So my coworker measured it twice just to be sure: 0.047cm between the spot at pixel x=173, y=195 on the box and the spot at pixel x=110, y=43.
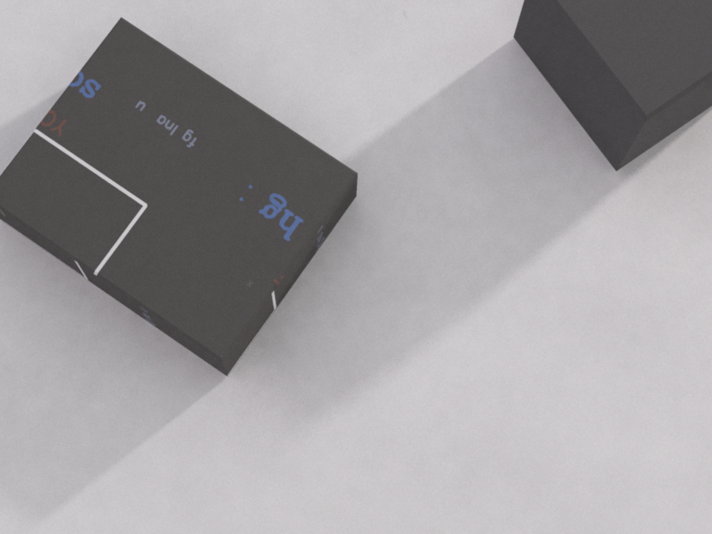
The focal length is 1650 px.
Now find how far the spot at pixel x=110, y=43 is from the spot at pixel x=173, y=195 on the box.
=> Roughly 5.2cm. The 0.047cm figure must have the wrong number or unit.
